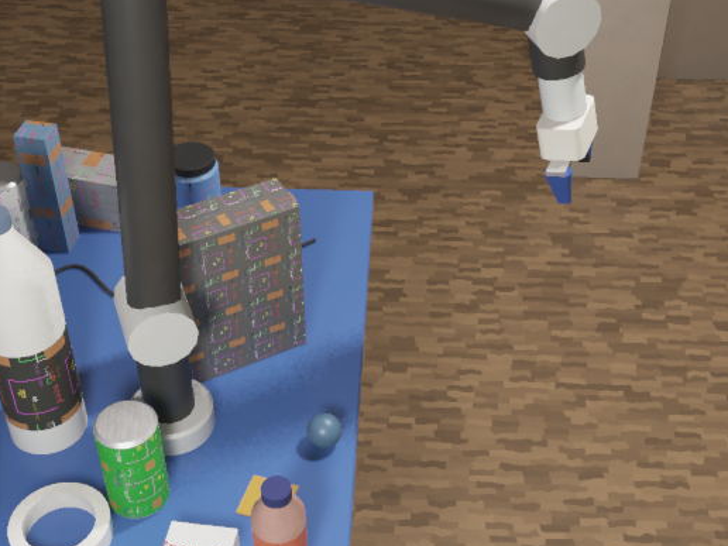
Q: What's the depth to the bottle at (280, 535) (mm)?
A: around 1124 mm
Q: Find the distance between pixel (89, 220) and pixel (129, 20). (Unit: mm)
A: around 678 mm
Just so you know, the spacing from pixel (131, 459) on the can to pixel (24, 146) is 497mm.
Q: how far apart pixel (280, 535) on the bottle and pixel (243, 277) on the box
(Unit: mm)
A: around 328 mm
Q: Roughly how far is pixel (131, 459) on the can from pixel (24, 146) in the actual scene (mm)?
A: 497 mm
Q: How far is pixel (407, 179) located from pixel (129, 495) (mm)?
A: around 1733 mm
